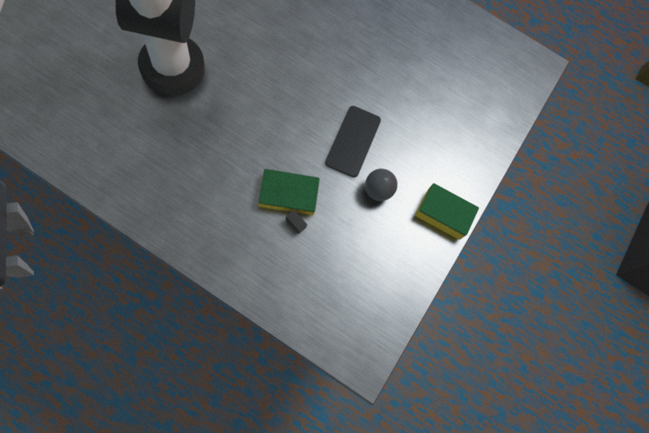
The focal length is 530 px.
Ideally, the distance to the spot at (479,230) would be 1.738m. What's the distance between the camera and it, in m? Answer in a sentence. In camera coordinates, the spot at (479,230) has a depth of 2.012m.
